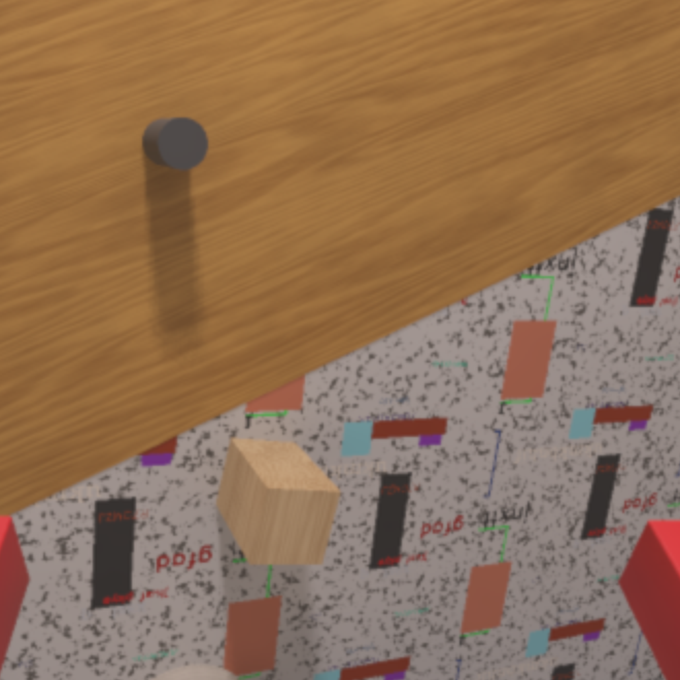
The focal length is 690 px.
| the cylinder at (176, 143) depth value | 29 centimeters |
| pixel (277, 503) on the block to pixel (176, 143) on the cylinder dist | 18 centimeters |
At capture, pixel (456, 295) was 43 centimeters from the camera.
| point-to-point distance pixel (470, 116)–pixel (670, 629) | 35 centimeters |
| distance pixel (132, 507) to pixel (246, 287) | 14 centimeters |
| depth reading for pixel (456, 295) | 43 centimeters |
